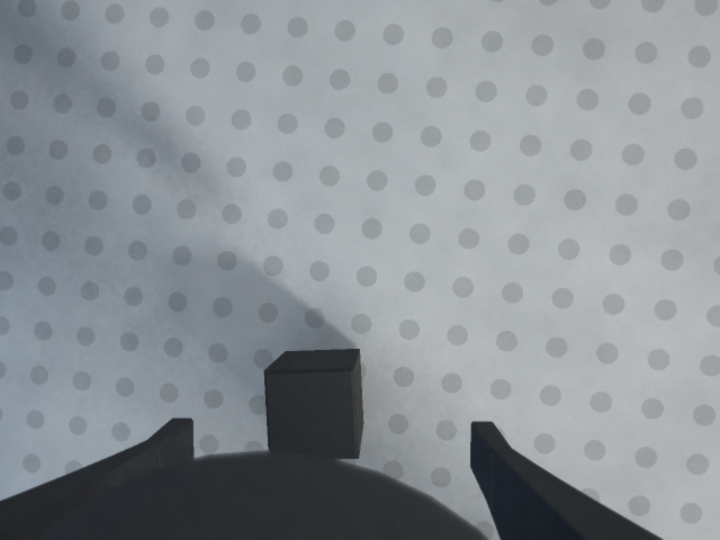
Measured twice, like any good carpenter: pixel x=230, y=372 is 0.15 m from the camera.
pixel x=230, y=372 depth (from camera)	0.15 m
